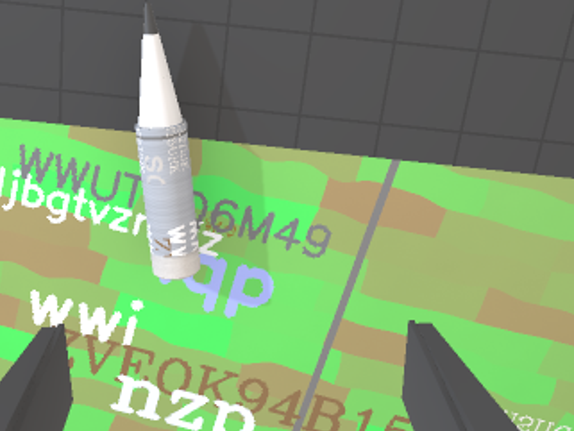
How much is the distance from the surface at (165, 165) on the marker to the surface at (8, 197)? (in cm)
About 6.7 cm.
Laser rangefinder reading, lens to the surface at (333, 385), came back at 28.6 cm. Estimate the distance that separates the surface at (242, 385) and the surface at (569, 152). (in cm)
About 15 cm.
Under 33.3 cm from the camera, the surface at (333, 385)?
Yes.
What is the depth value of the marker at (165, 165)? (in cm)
About 23.2 cm.
